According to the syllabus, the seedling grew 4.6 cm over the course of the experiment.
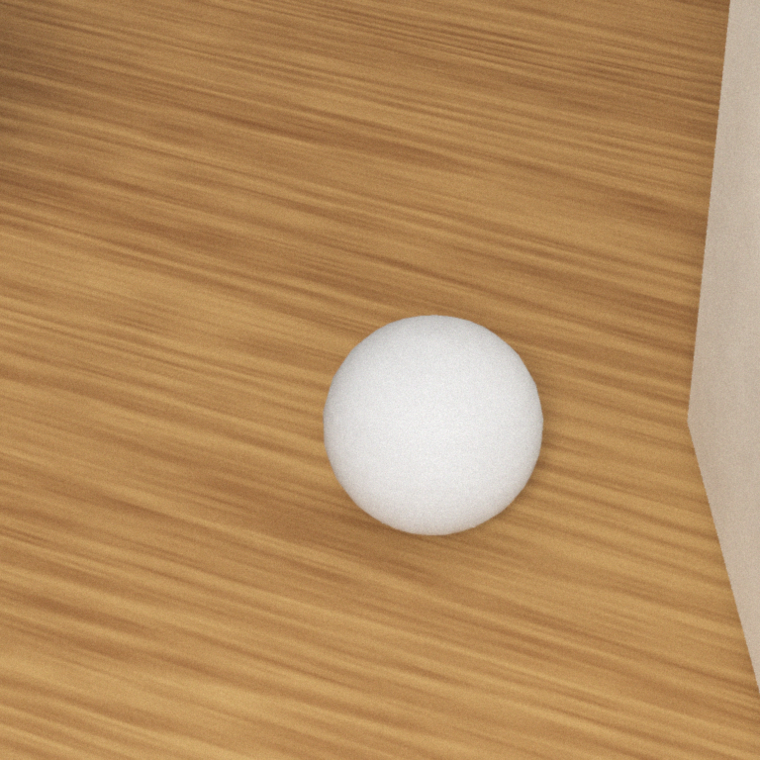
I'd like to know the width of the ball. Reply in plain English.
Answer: The physical width of the ball comes out to 4.3 cm.
